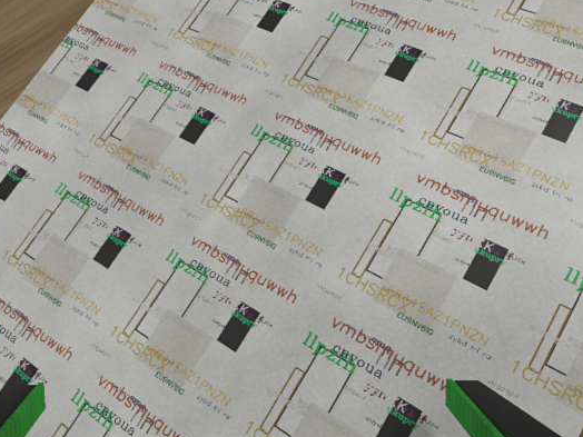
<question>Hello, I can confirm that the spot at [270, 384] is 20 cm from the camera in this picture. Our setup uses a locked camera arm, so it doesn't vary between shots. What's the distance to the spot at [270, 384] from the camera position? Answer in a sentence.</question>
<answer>The camera sees the spot at [270, 384] at a depth of 20 cm.</answer>
